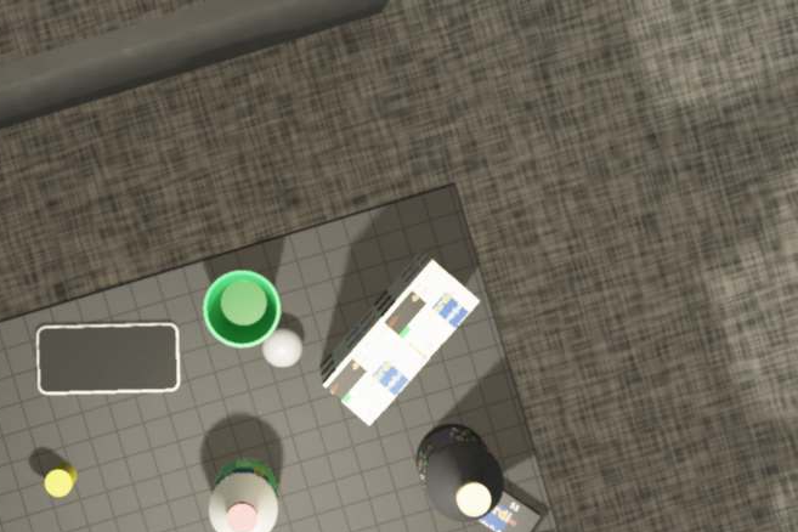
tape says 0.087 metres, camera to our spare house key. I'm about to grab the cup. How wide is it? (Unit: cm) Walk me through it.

Distance from the camera ≈ 248.0 cm
Edge pixels: (204, 309), (279, 309)
Apparent size = 279 - 204 = 75 px
Focal length ≈ 2450 px
True size = distance from the camera · apparent size / focal length = 248.0 · 75 / 2450 = 7.6 cm
